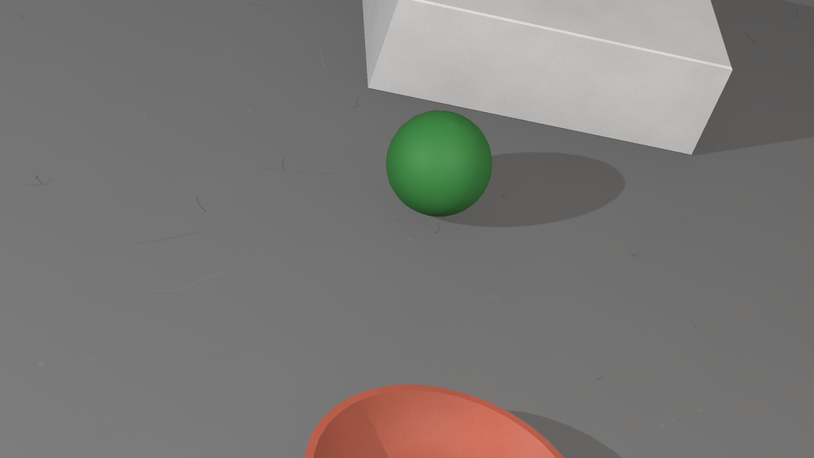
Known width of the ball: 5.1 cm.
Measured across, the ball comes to 5.1 cm.
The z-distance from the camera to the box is 101.6 cm.
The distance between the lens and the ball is 92.9 cm.
